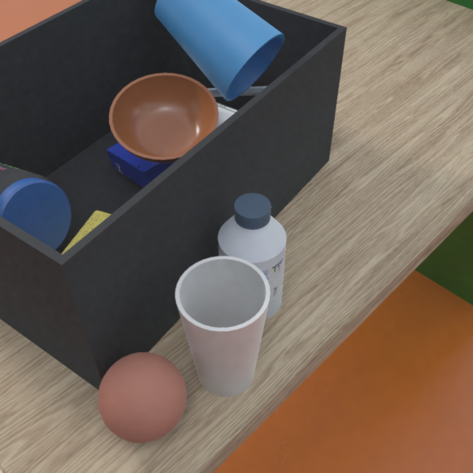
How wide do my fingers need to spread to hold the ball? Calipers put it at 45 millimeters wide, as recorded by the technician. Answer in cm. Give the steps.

Actual span = 4.5 cm (as stated)
No estimate is needed, so the answer is 4.5 cm.
